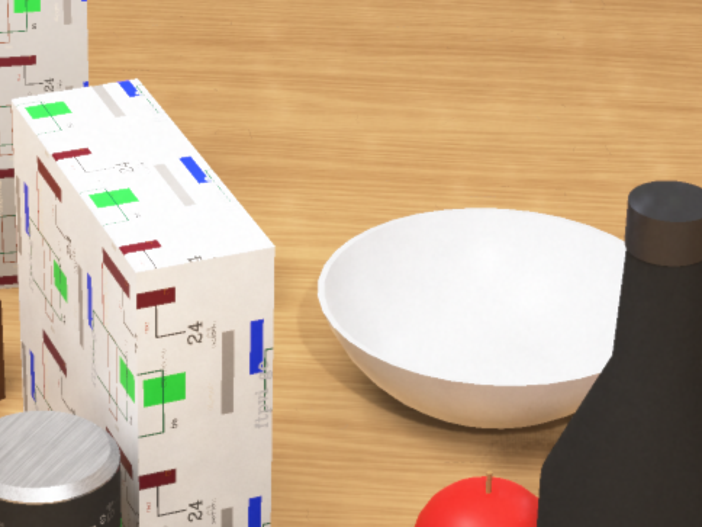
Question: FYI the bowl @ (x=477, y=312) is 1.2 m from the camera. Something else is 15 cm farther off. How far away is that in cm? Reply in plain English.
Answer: It works out to 135 cm.

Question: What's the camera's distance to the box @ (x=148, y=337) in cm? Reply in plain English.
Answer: It's 92.1 cm away.

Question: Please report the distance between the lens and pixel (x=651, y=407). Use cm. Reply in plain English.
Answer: 81.2 cm from the camera.

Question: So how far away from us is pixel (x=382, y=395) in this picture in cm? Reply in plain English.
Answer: Depth: 115.8 cm.

